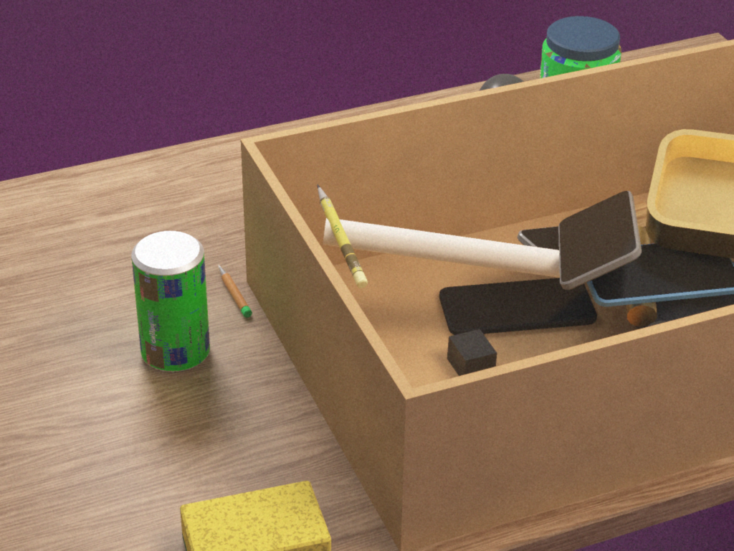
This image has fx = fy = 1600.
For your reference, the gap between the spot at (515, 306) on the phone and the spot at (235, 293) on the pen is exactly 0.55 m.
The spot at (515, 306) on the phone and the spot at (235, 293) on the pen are 0.55 m apart.
